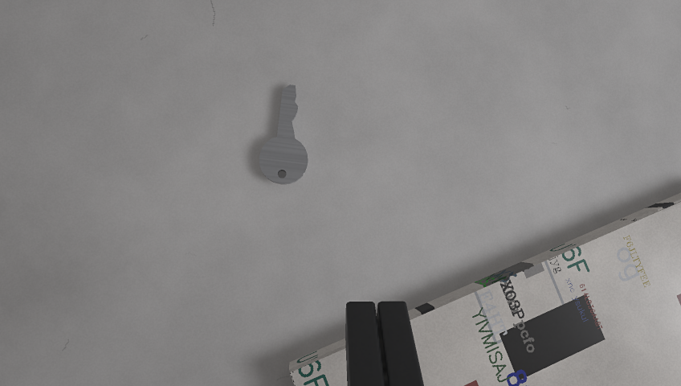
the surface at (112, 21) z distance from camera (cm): 18.8
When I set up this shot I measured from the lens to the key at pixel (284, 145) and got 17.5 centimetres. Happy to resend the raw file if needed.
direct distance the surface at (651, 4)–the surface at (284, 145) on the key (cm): 19.9
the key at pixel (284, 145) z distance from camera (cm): 17.5
